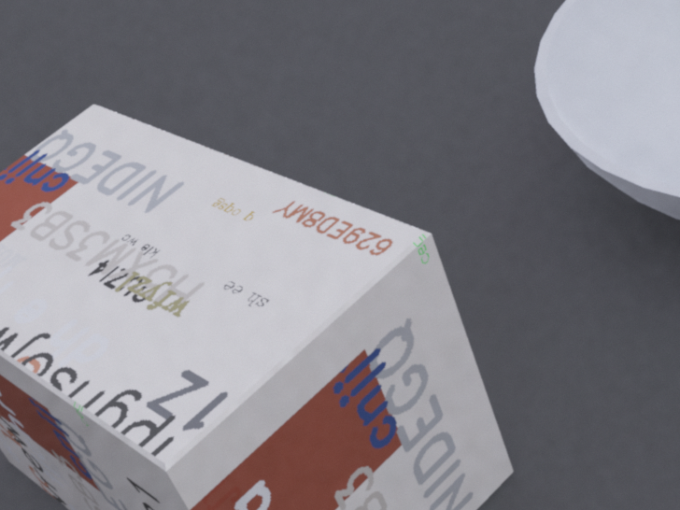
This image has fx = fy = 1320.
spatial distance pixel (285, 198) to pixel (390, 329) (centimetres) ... 4.2
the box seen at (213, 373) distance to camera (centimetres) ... 24.5
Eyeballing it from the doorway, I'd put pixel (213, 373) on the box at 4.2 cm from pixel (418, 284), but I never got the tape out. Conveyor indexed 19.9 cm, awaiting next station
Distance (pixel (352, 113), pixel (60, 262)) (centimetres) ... 17.3
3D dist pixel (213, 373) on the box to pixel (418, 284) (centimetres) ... 4.5
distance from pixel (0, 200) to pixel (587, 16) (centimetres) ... 17.3
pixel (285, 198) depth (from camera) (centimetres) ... 28.2
